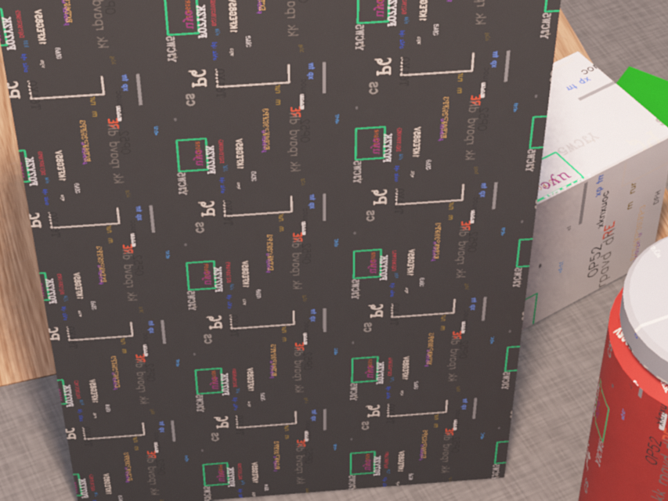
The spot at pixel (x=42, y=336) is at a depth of 0.844 meters.
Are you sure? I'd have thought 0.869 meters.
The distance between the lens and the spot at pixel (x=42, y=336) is 0.844 meters.
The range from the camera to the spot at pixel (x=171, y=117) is 0.62 meters.
